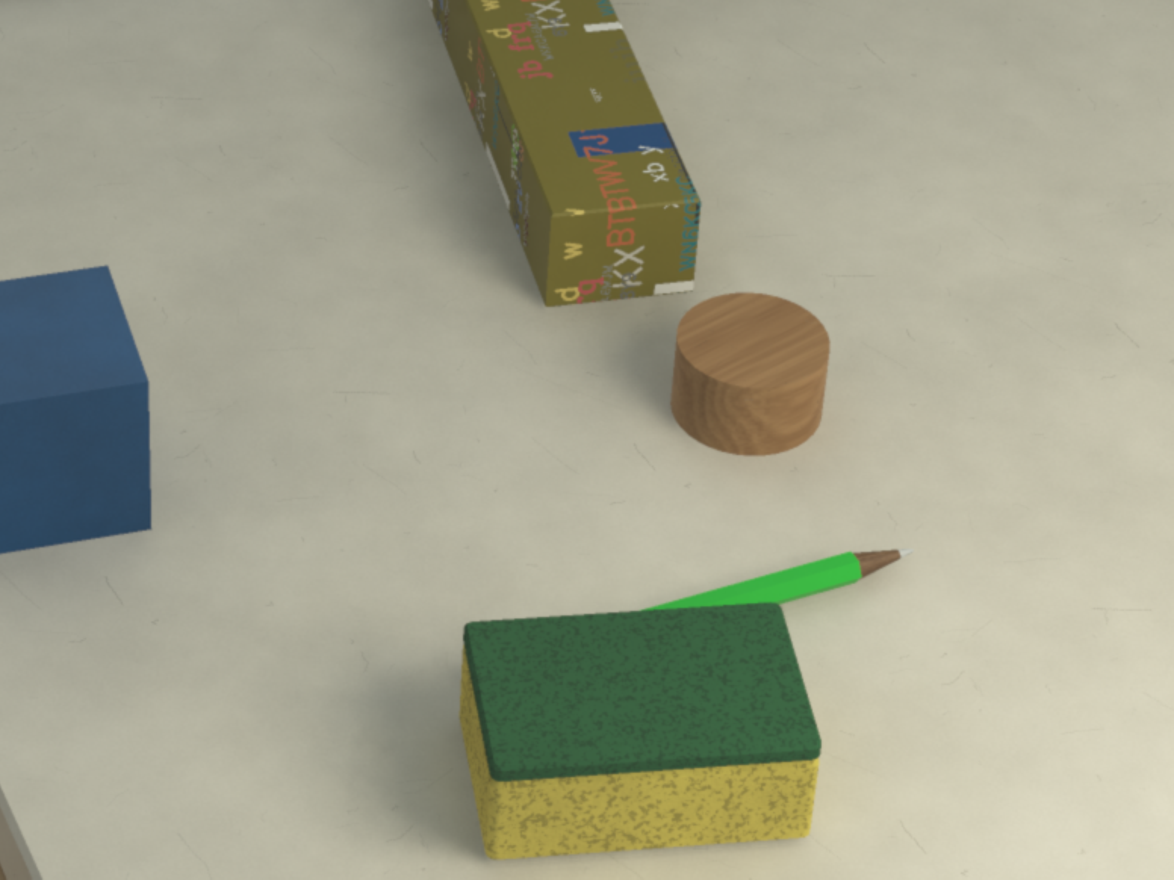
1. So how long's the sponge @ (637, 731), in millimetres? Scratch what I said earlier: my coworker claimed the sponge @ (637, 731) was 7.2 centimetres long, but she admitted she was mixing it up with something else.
95 mm.
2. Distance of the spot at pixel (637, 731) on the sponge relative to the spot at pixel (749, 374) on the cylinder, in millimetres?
172 mm.
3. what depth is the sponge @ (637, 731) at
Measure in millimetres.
1009 mm.
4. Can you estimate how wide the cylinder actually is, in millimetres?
47 mm.
